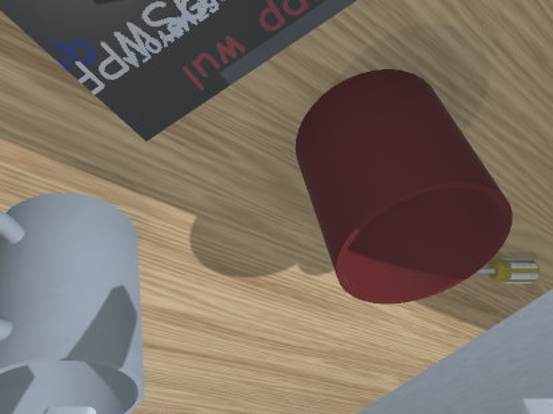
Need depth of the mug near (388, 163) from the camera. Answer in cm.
About 23.5 centimeters.
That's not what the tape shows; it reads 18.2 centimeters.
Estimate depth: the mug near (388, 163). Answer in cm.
The depth is 18.2 centimeters.
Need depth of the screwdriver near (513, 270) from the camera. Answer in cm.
It's 32.1 centimeters away.
